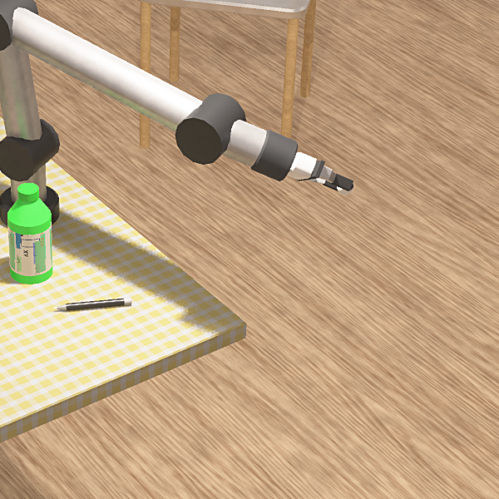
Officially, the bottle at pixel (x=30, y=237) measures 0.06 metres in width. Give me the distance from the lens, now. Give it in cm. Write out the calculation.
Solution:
Real size: about 6.0 cm (from the question)
Edge pixels: (8, 234), (51, 232)
Size in the image = sqrt((51 - 8)^2 + (234 - 232)^2) = 43 px
Focal length: about 1650 px
Distance = focal length * real size / size in the image = 1650 * 6.0 / 43 = 230.2 cm
